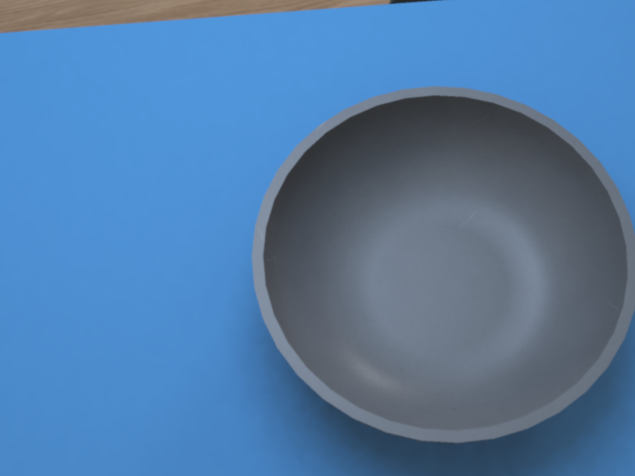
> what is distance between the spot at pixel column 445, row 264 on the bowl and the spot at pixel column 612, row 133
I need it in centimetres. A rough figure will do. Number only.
7
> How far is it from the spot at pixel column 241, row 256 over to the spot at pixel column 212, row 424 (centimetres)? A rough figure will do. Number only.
5
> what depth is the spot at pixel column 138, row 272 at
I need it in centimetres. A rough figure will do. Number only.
32
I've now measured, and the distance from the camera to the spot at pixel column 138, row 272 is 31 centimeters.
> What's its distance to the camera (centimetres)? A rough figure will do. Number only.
31
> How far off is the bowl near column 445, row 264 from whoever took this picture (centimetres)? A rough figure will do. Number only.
30
